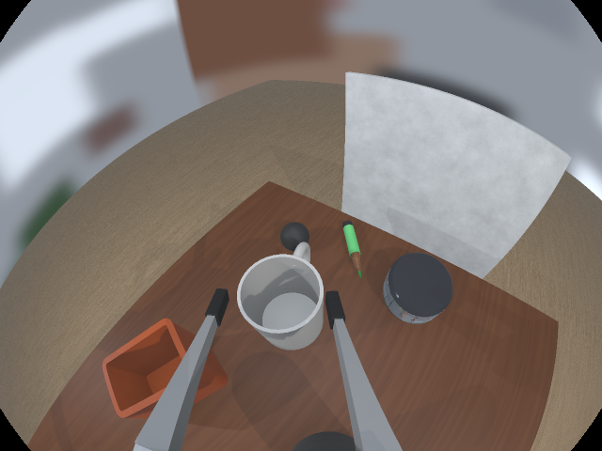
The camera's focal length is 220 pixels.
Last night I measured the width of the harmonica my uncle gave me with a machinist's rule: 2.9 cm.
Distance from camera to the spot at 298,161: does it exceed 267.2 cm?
No
